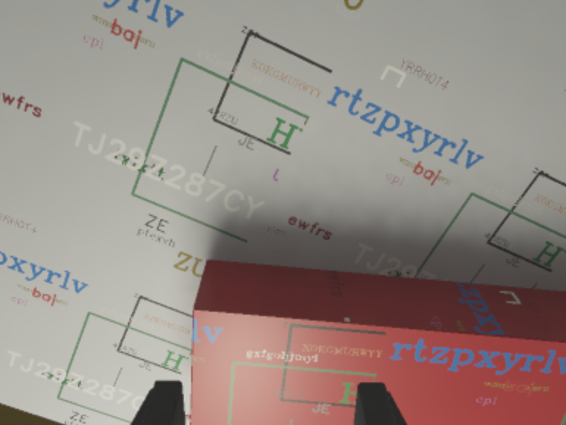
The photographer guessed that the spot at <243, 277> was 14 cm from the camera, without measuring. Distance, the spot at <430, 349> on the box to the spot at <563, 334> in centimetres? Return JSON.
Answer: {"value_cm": 7.6}
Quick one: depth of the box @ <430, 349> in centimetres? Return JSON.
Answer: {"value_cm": 27.7}
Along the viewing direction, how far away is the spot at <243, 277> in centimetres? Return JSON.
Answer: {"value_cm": 29.9}
